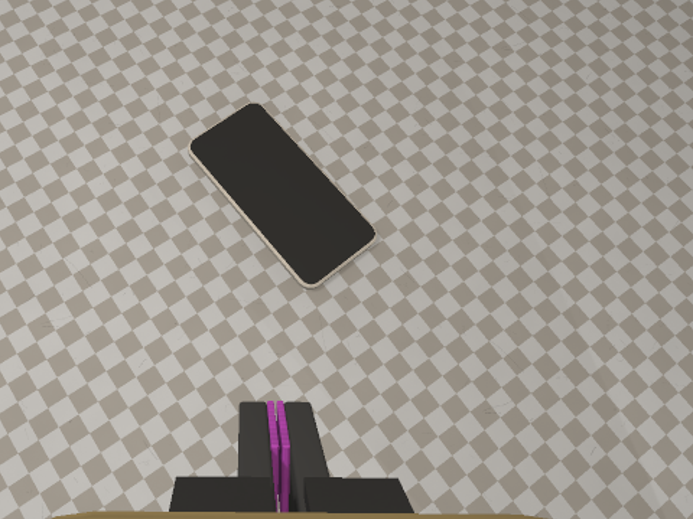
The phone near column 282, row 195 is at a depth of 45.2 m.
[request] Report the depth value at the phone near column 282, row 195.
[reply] About 45.2 centimeters, going by the photo. Is 45.2 m a typo?
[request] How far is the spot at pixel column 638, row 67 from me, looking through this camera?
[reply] About 57.3 centimeters.
